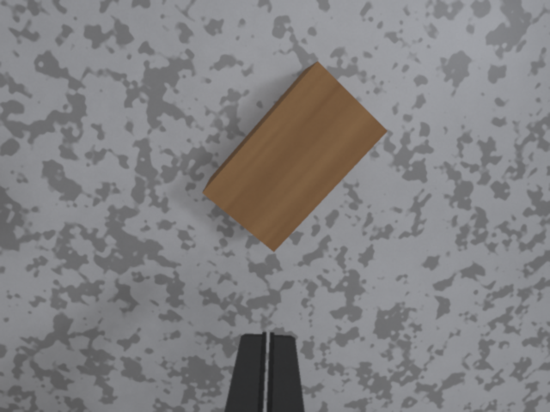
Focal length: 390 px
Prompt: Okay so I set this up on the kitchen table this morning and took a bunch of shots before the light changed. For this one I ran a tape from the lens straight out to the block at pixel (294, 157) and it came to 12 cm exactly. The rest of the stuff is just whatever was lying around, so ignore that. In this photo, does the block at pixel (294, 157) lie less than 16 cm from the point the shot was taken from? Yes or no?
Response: Yes.

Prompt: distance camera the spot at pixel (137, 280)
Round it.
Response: Around 15 cm.

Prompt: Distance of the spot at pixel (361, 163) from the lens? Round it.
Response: Around 15 cm.

